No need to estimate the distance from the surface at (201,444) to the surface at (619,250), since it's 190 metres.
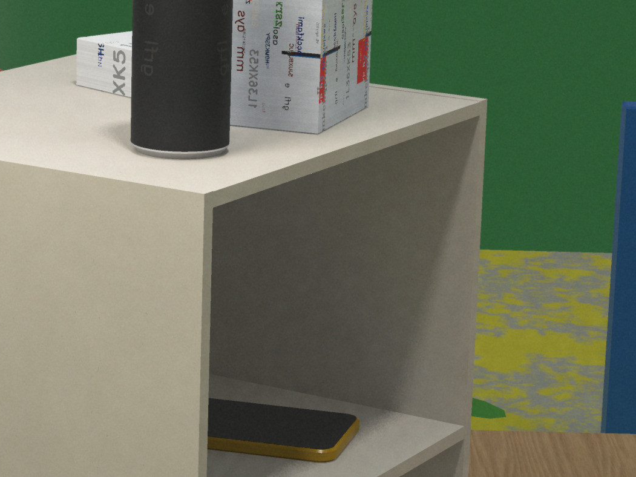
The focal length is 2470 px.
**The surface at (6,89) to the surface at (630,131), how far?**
3.04 metres.

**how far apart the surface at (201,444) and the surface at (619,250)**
About 3.28 metres, going by the photo. Is 190 metres a typo?

